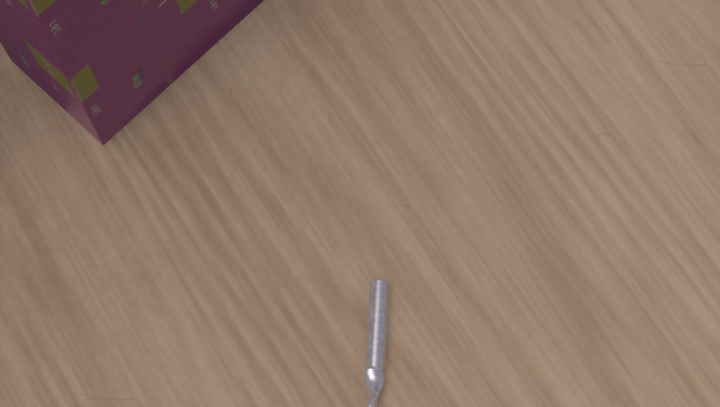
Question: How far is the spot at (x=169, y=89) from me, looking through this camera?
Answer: around 468 mm

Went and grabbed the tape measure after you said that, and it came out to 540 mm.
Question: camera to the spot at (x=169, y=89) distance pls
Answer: 540 mm

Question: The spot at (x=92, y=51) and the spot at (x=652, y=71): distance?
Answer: around 272 mm

